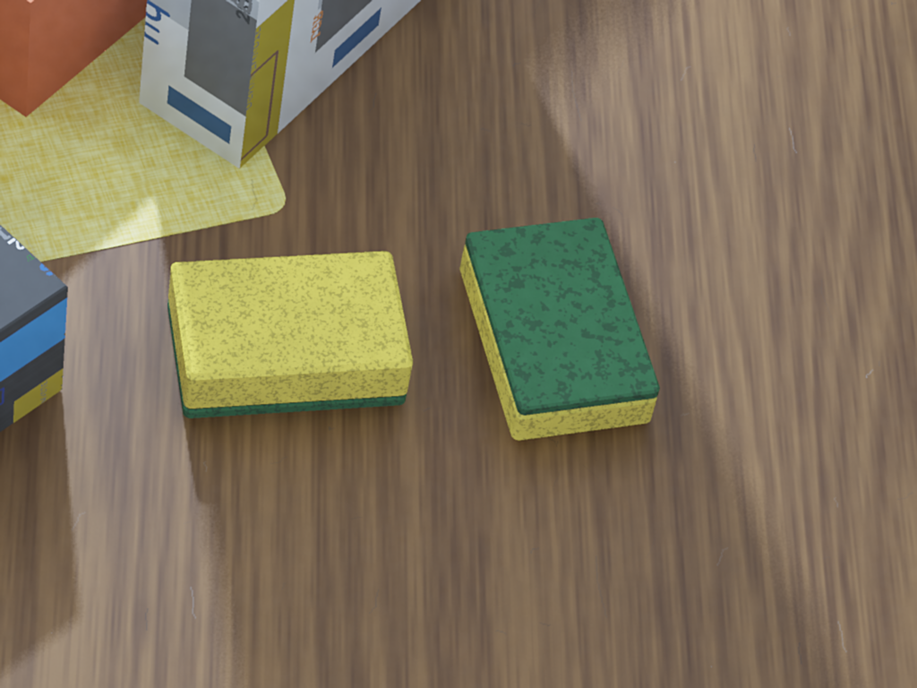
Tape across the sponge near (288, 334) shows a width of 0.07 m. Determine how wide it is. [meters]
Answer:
0.07 m
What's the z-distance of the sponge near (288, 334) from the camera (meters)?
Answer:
1.51 m
